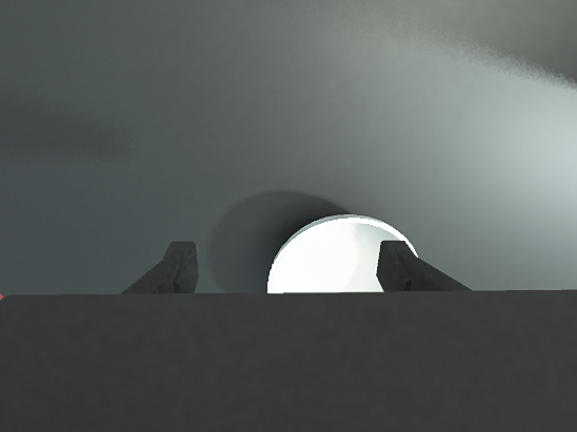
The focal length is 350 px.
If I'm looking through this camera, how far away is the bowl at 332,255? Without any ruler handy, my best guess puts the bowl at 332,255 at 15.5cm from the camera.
25.8cm
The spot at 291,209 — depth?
24.3cm
